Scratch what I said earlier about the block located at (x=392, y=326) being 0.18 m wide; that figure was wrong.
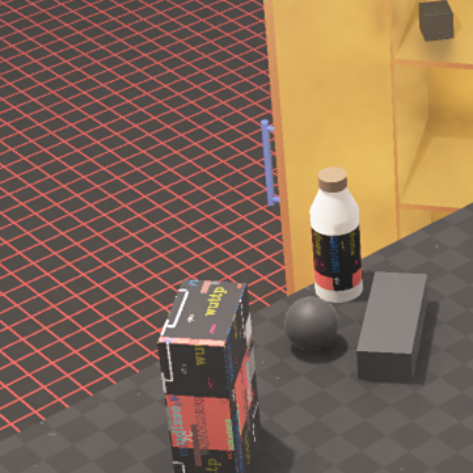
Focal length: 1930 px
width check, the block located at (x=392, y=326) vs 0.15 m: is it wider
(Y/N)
N

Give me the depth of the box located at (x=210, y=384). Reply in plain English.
It's roughly 1.76 m from the lens.

